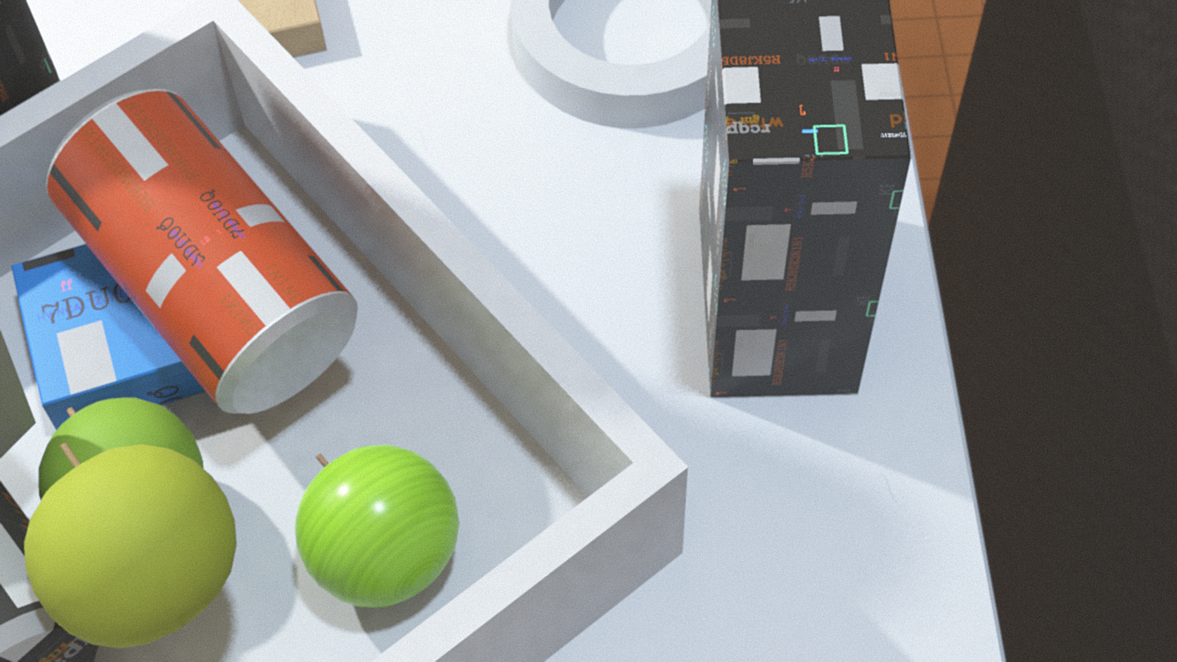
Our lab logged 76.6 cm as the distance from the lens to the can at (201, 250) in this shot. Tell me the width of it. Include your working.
Depth ≈ 76.6 cm (from the question)
Opposite edges: (134, 303), (263, 193)
Size in the image = √((263 - 134)² + (303 - 193)²) = 170 px
Focal length ≈ 1790 px
Actual size = depth × size in the image / focal length = 76.6 × 170 / 1790 = 7.3 cm
